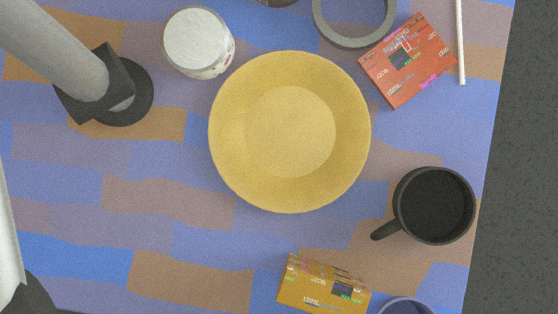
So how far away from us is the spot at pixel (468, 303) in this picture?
Estimated at 197.7 centimetres.

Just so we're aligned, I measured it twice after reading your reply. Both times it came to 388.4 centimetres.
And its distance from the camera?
No need to estimate: it's 388.4 centimetres.

